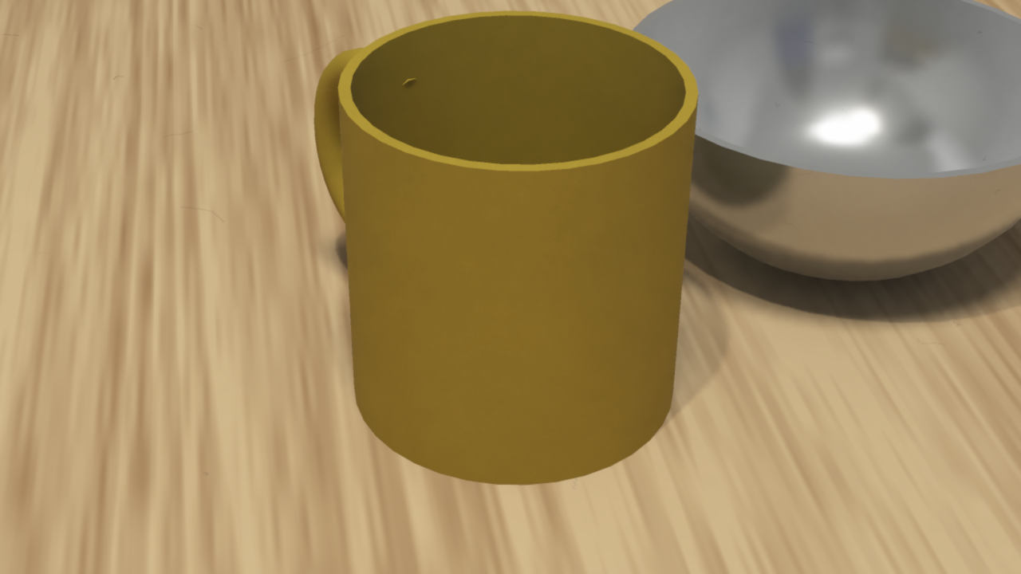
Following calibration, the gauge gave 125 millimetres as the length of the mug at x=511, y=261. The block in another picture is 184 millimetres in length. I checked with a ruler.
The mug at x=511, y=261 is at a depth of 366 millimetres.
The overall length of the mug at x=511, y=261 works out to 125 millimetres.
